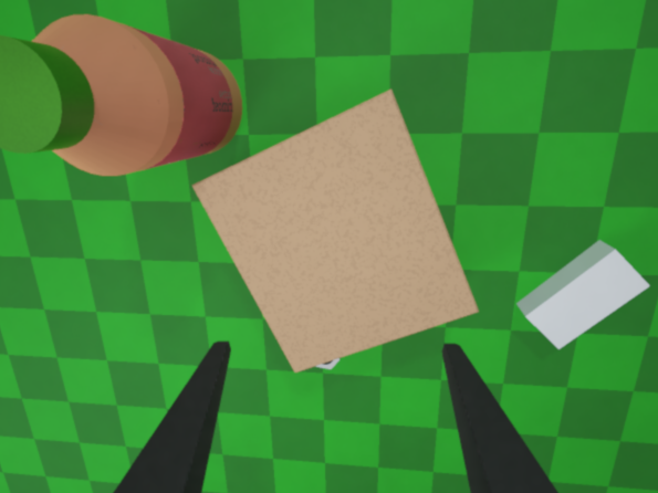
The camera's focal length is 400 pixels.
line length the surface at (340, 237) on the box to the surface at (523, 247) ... 0.107 m
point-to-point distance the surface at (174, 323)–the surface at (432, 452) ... 0.193 m
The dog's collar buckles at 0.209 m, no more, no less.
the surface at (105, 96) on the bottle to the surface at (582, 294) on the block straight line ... 0.229 m
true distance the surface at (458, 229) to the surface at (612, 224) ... 0.079 m
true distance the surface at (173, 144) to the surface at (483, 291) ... 0.179 m
